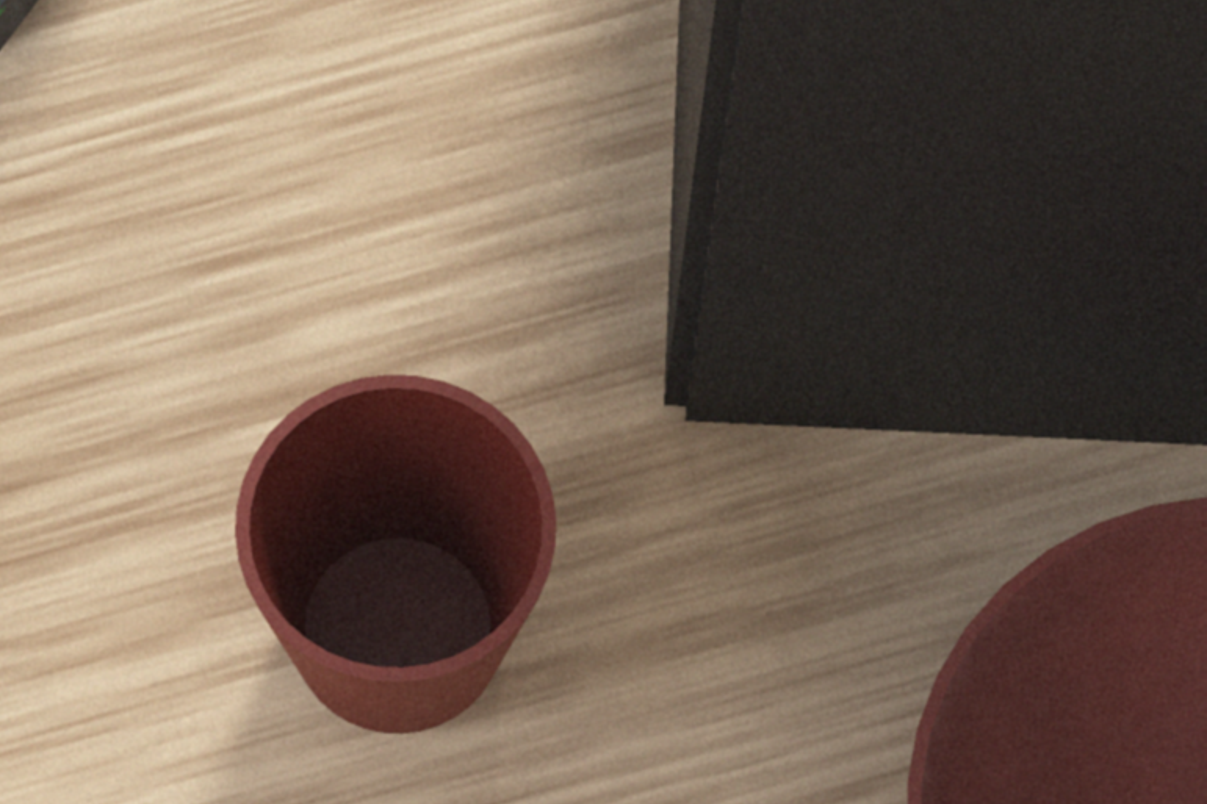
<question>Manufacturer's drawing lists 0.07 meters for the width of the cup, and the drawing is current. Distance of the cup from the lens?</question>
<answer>1.31 meters</answer>
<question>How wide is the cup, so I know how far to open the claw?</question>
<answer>0.07 meters</answer>
